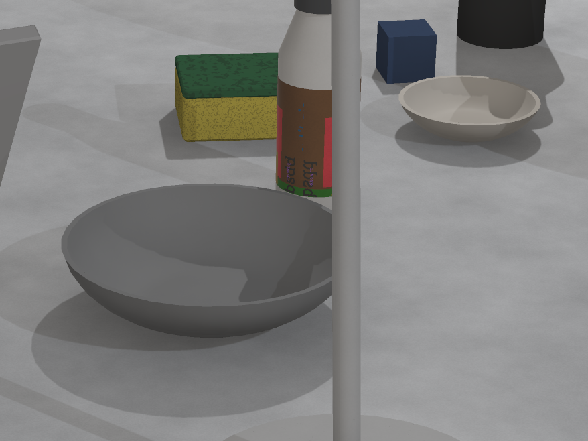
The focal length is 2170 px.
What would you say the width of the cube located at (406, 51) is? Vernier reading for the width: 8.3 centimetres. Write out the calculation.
Actual size: about 8.3 cm (from the question)
So the width is 8.3 cm.
